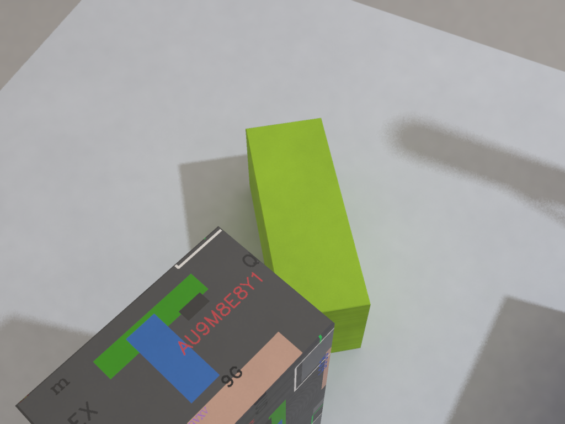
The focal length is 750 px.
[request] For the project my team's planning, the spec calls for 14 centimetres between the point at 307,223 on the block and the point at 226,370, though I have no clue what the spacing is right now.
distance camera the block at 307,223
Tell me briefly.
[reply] Roughly 41.5 centimetres from the viewpoint.
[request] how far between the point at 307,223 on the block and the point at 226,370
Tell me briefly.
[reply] Around 16.2 centimetres, point to point.
